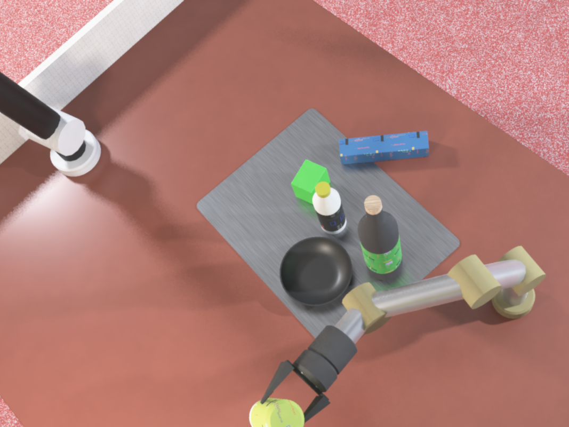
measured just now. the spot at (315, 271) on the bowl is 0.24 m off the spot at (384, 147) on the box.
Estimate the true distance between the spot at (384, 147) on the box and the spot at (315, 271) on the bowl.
0.24 m.

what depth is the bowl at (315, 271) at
1.27 m.

